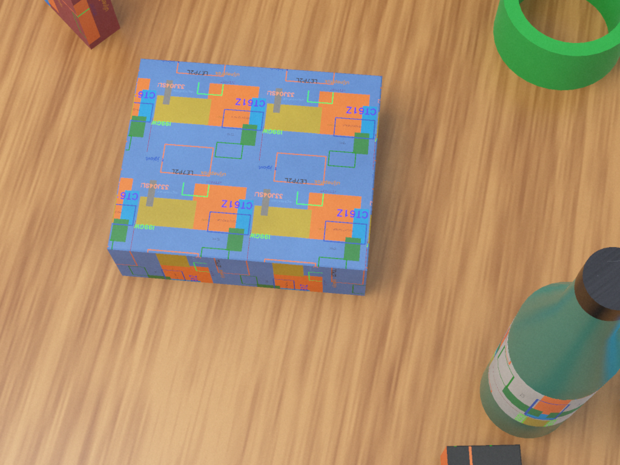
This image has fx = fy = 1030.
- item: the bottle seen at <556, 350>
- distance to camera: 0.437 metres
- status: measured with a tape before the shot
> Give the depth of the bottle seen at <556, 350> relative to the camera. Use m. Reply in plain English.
The camera is 0.437 metres from the bottle seen at <556, 350>.
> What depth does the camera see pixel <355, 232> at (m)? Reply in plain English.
That's 0.558 metres.
